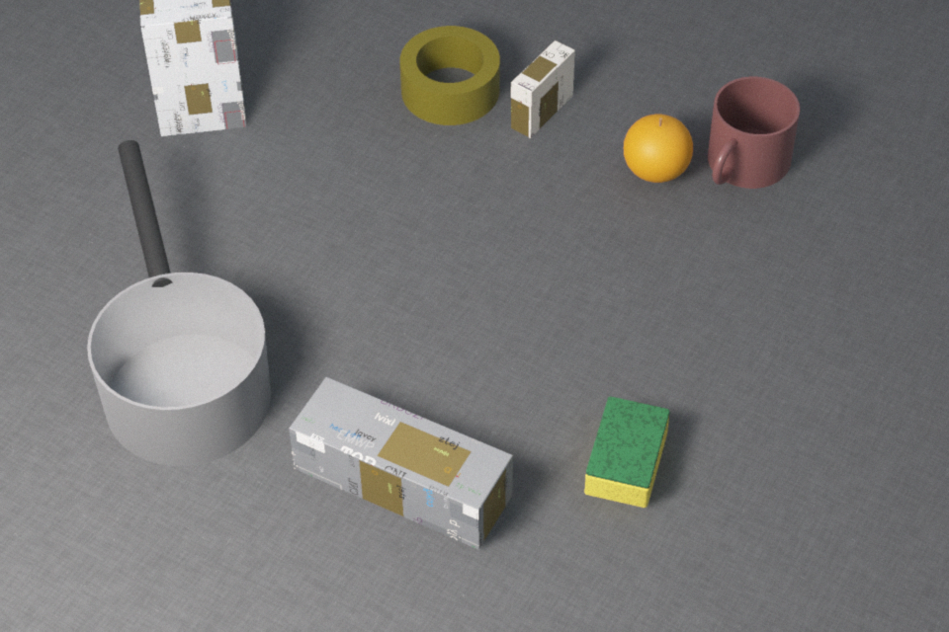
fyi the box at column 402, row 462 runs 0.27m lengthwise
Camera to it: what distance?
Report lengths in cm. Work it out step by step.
True size = 27.0 cm (as stated)
Opposite edges: (298, 415), (505, 506)
Size in the image = sqrt((505 - 298)^2 + (506 - 415)^2) = 226 px
Focal length ≈ 1970 px
Depth = focal length * true size / size in the image = 1970 * 27.0 / 226 = 235.4 cm
